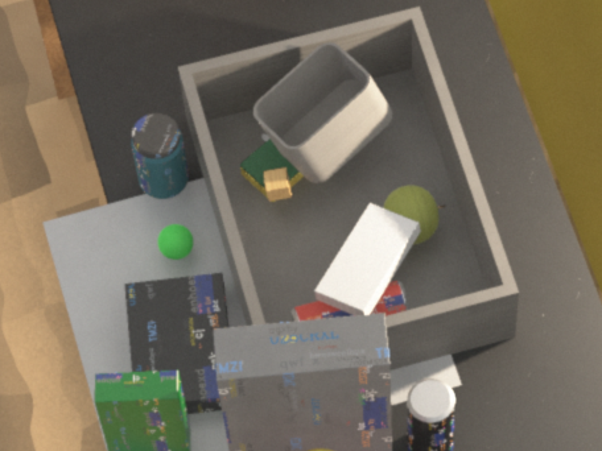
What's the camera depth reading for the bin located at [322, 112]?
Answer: Approximately 3.06 metres
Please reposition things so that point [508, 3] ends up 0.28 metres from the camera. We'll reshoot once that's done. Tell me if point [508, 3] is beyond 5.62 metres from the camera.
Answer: No
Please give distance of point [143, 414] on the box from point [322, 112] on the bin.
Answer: Approximately 0.48 metres
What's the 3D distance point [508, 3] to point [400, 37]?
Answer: Approximately 0.84 metres
